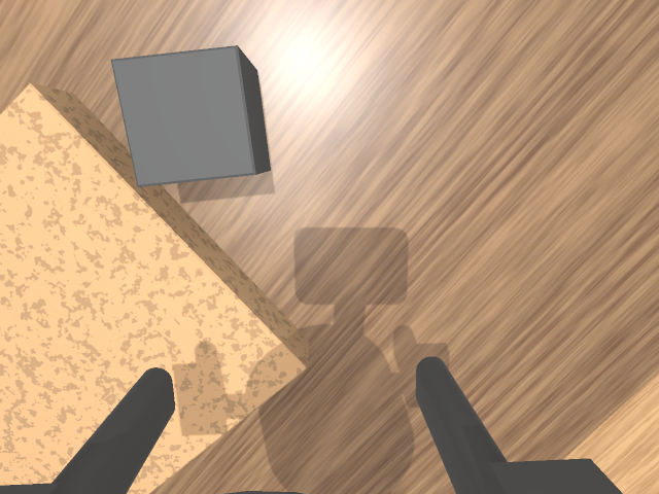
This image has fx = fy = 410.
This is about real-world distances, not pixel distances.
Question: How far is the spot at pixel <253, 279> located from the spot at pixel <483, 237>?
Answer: Approx. 119 millimeters

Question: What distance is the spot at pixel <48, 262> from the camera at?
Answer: Approx. 176 millimeters

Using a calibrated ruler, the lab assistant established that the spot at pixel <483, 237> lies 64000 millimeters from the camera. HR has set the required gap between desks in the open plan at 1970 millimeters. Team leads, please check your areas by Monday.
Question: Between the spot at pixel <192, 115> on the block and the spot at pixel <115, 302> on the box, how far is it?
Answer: Approx. 91 millimeters

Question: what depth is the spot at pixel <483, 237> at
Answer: That 64000 millimeters doesn't fit this picture. I'd estimate 206 millimeters.

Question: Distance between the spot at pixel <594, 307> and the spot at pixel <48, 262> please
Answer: Approx. 266 millimeters

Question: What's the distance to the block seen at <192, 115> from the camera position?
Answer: Approx. 148 millimeters

